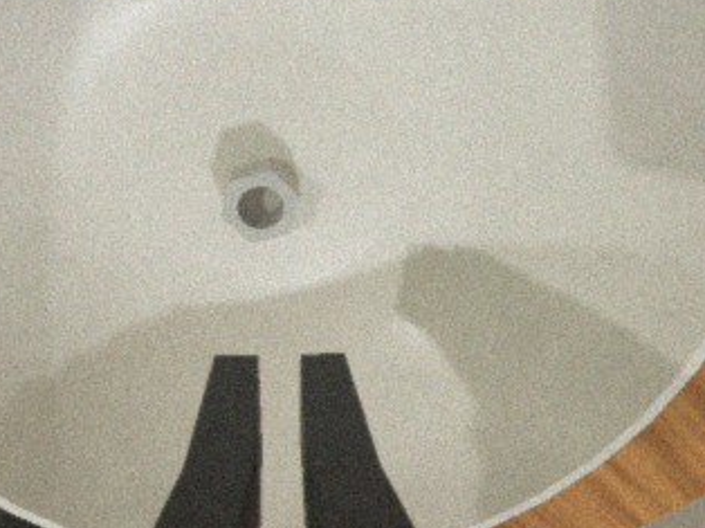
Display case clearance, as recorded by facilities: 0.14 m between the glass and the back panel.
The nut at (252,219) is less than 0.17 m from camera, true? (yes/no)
Yes.
